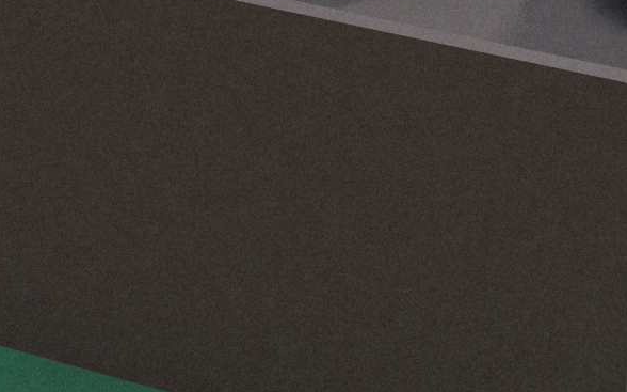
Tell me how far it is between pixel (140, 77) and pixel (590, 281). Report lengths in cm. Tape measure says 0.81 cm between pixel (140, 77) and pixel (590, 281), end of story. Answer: That 0.81 cm doesn't fit this picture. I'd estimate 16.8 cm.
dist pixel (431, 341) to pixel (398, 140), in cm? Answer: About 7.9 cm
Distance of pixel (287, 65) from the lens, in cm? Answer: About 82.2 cm
